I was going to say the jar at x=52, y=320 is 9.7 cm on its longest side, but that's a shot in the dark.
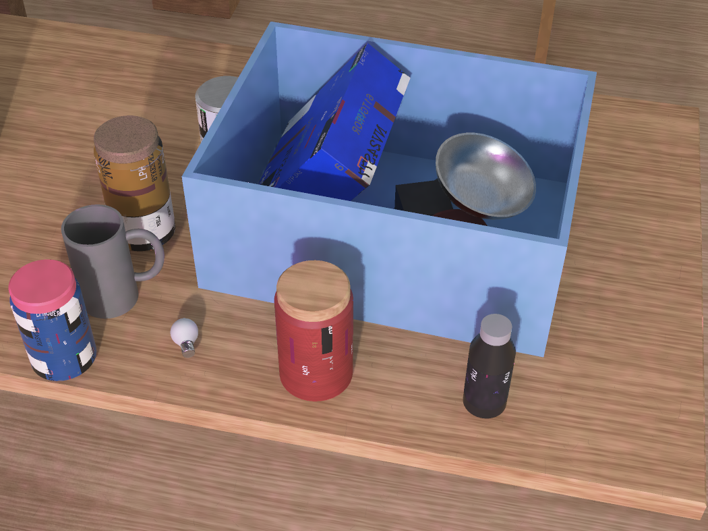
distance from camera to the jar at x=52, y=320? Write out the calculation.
True size ≈ 13.2 cm
Opposite edges: (33, 261), (72, 378)
Size in pixels = √((72 − 33)² + (378 − 261)²) = 123 px
Focal length ≈ 1050 px
Depth = focal length × true size ÷ size in pixels = 1050 × 13.2 ÷ 123 = 112.7 cm
